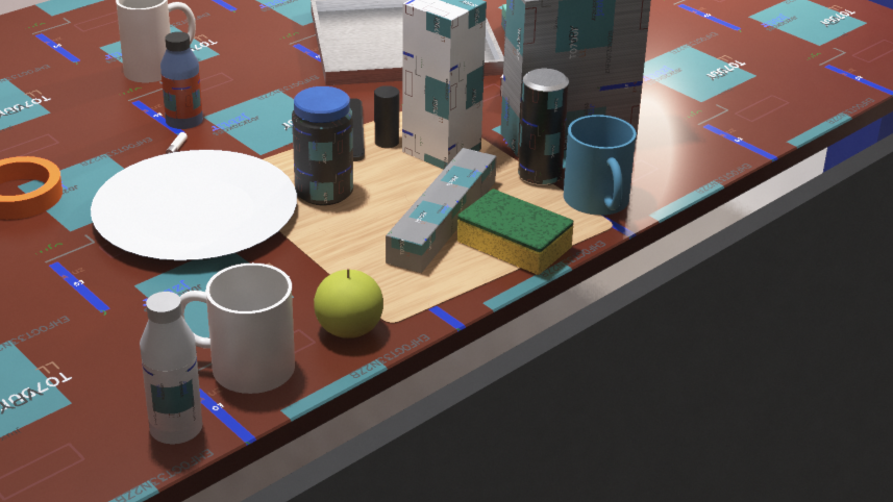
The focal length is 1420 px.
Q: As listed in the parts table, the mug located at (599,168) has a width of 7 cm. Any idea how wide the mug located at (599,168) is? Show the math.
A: Physical size ≈ 7.0 cm (given)
No estimate is needed, so the answer is 7.0 cm.
